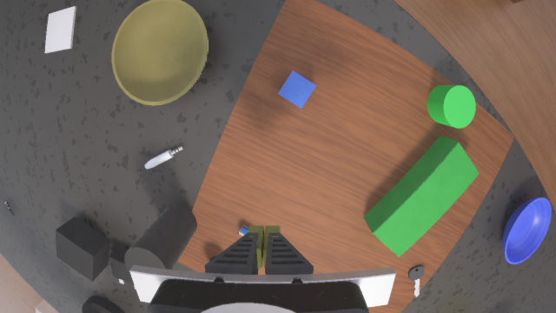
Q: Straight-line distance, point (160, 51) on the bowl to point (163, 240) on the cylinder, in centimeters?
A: approximately 16.1 cm
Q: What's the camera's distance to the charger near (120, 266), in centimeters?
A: approximately 24.8 cm
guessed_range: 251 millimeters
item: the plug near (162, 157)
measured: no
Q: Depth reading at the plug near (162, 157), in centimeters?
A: approximately 23.1 cm
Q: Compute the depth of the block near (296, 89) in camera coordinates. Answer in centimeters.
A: approximately 20 cm
